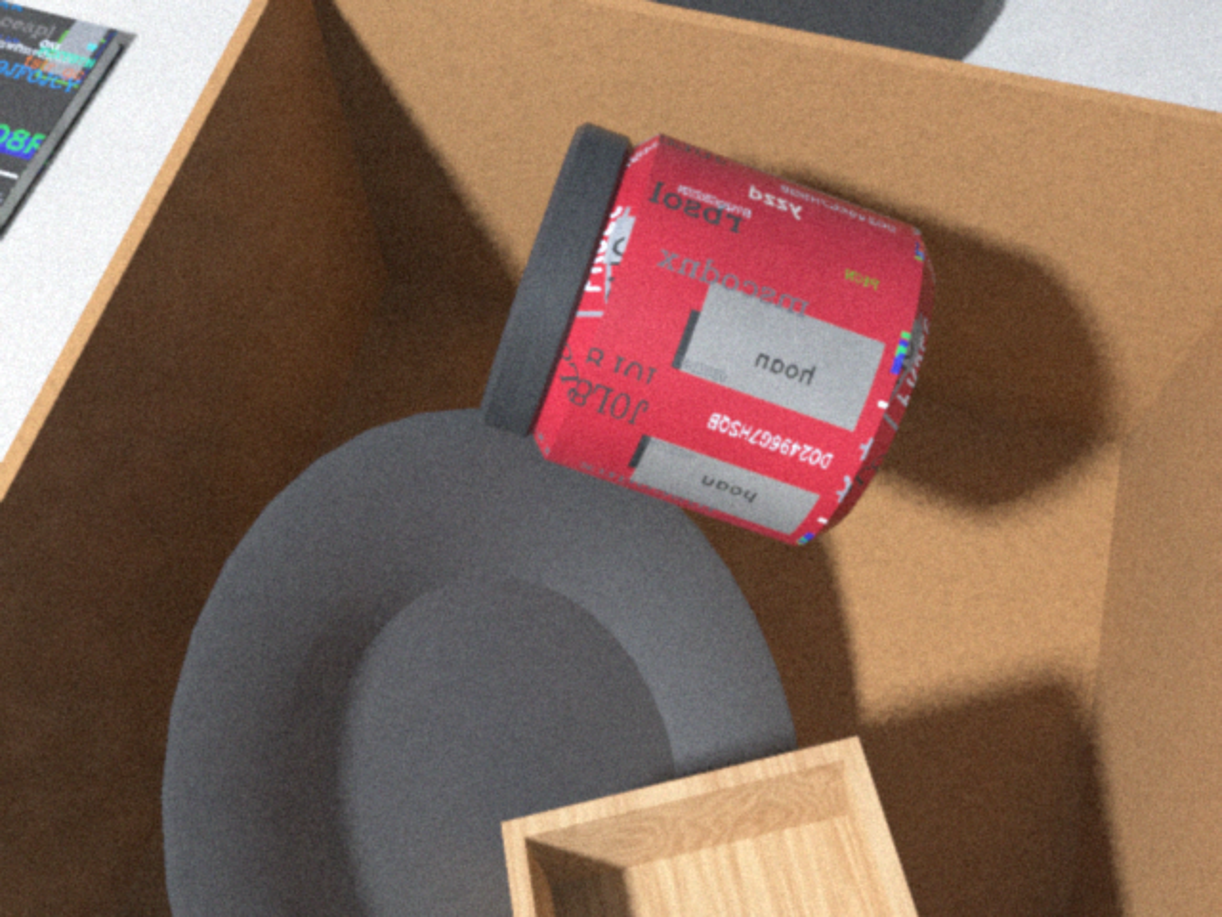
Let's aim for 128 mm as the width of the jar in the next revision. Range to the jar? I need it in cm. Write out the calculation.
Actual size ~ 9.4 cm
Edge pixels: (526, 269), (907, 402)
Size in the image = sqrt((907 - 526)**2 + (402 - 269)**2) = 404 px
Focal length ~ 1330 px
Distance = focal length * actual size / size in the image = 1330 * 9.4 / 404 = 30.9 cm
